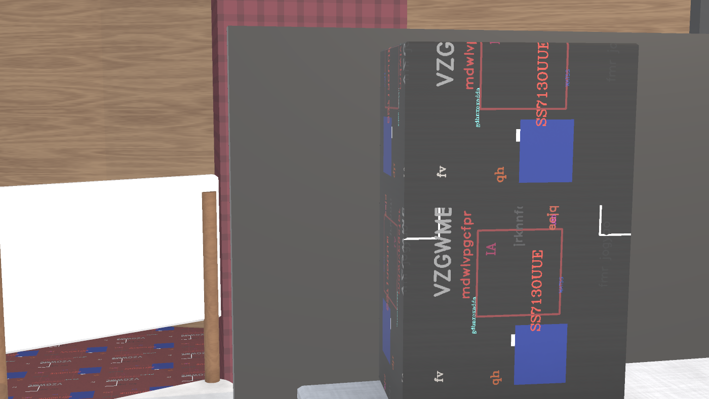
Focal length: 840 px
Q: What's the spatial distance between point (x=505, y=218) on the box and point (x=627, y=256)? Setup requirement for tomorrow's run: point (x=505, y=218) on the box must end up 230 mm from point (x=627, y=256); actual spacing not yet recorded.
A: 53 mm
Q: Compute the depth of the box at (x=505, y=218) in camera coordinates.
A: 329 mm
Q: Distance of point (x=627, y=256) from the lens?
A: 337 mm
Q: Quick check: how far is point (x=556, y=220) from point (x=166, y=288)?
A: 1265 mm
